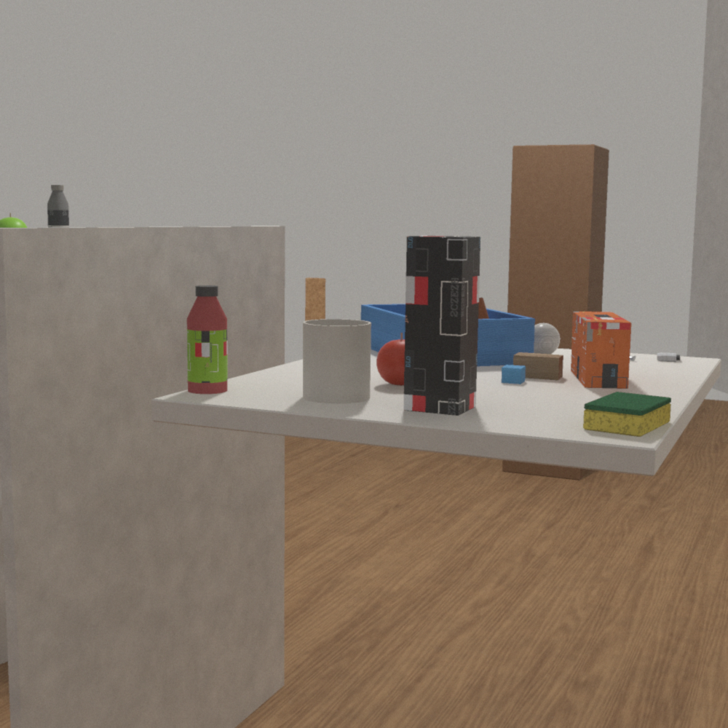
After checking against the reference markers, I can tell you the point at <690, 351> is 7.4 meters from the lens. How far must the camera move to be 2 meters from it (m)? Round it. 5.4 meters
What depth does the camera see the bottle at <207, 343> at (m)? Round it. ~1.5 meters
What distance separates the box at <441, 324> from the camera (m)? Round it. ~1.4 meters
